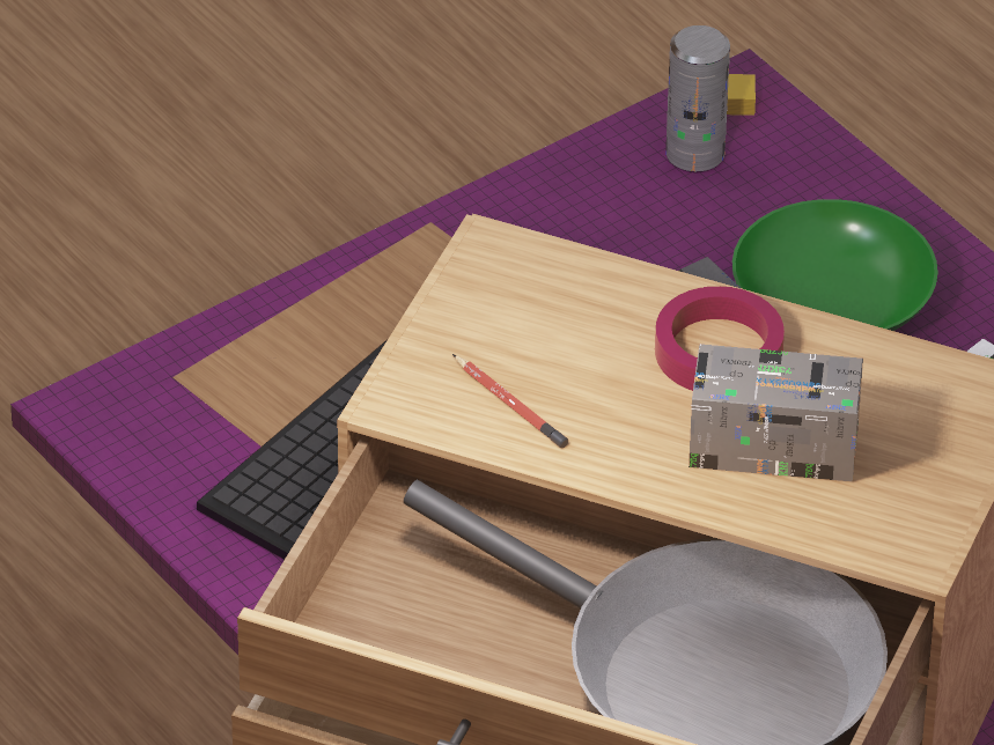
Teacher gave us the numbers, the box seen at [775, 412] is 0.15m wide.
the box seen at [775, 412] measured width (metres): 0.15
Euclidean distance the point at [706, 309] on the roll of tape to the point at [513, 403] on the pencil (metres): 0.22
